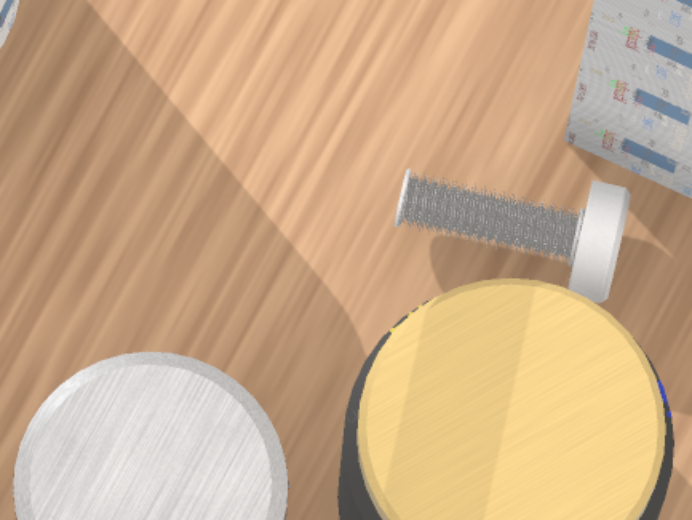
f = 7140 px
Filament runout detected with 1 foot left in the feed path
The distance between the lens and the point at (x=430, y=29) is 6 feet.
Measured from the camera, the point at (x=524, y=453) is 6 feet away.
